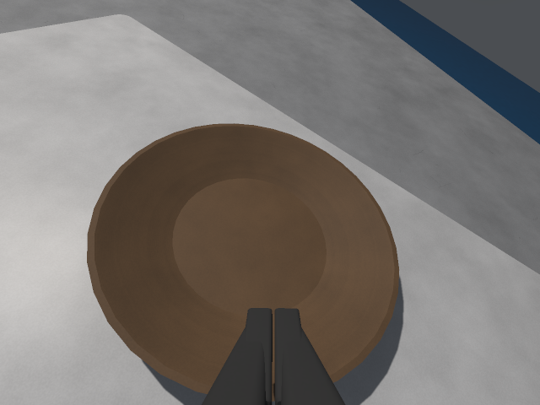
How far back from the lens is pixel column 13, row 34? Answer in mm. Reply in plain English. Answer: That's 252 millimeters.
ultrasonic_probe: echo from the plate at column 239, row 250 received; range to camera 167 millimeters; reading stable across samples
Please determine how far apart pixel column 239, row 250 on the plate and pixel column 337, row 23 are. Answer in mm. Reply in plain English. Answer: 475 millimeters
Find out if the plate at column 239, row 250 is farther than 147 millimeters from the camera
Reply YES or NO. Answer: YES
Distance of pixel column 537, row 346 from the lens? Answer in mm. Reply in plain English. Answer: It's 178 millimeters away.
